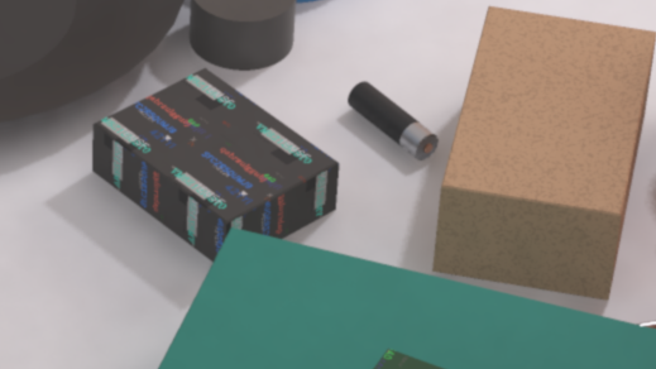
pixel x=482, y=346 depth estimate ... 1.45 meters
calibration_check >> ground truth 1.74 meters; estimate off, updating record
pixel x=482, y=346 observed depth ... 1.74 meters
